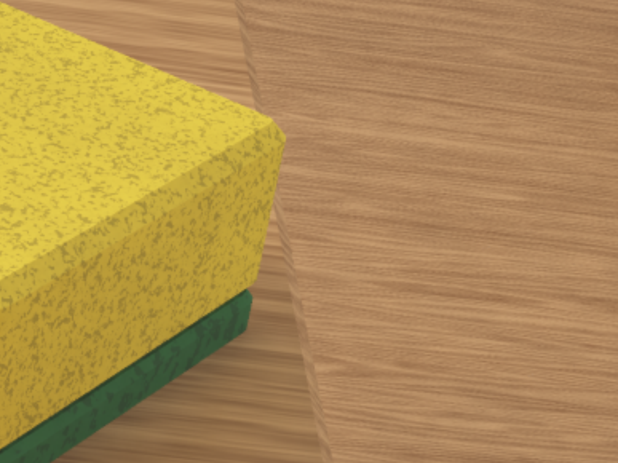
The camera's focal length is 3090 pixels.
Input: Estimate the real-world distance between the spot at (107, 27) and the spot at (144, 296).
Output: 110 millimeters.
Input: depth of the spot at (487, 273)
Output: 2005 millimeters.
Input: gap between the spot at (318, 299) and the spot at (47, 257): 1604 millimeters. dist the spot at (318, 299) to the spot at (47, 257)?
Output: 1604 millimeters.
